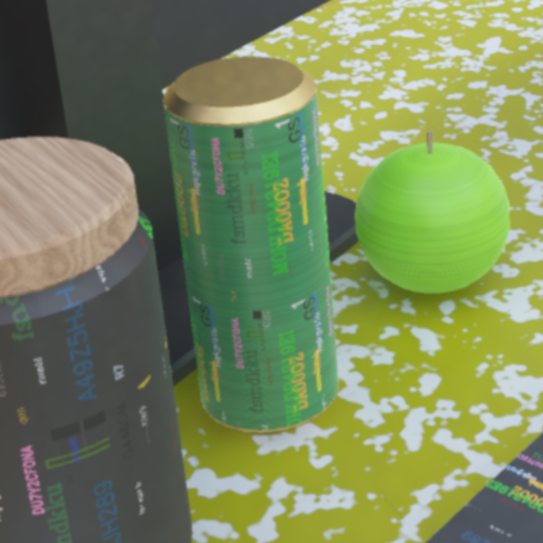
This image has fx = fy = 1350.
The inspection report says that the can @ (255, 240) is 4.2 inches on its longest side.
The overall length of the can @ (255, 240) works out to 4.2 inches.
